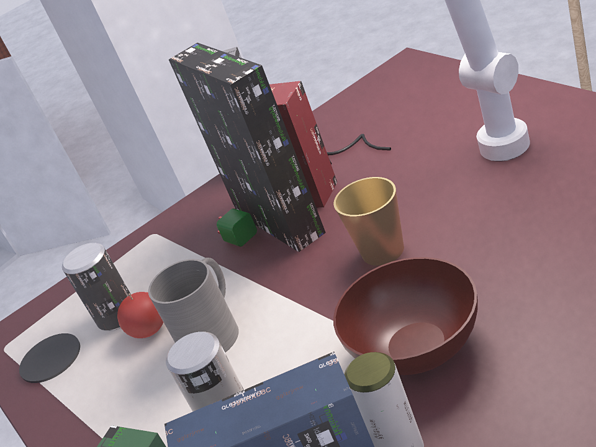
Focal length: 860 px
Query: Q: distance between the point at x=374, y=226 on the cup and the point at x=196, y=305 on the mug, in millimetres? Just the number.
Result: 258
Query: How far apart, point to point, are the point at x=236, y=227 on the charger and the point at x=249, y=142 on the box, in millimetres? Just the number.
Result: 184
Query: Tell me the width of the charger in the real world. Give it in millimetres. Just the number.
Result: 57
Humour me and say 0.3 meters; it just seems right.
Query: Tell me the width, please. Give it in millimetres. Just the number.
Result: 57
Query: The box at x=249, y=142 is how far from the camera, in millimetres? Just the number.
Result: 1194
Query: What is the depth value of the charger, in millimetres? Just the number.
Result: 1332
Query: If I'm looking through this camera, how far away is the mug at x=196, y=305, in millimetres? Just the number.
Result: 1109
